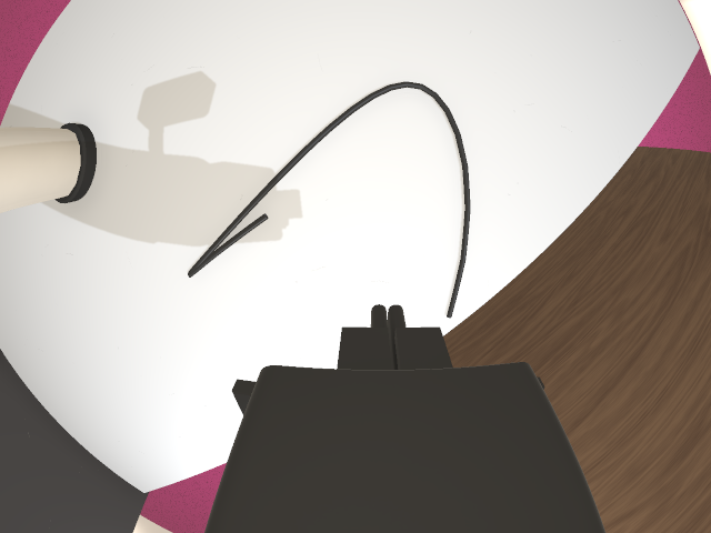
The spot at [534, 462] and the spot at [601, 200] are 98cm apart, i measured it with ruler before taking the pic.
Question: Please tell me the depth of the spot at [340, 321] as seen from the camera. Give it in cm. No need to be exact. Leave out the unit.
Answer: 25

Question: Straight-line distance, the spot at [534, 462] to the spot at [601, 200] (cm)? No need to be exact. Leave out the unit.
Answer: 98

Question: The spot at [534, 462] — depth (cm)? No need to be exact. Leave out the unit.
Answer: 3

